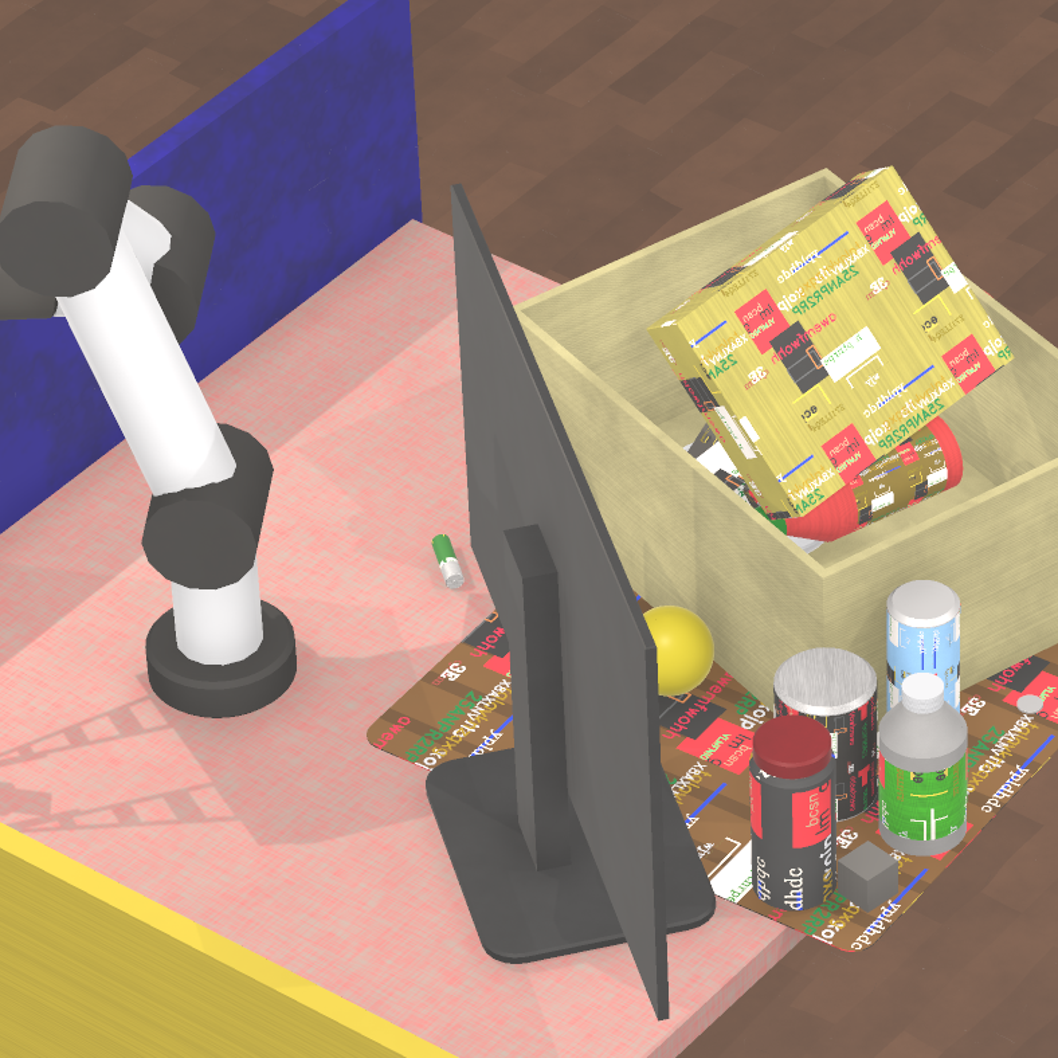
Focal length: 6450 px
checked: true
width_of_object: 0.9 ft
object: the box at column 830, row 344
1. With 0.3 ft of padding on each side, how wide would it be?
1.5 ft
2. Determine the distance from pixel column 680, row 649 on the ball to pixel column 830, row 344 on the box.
1 ft
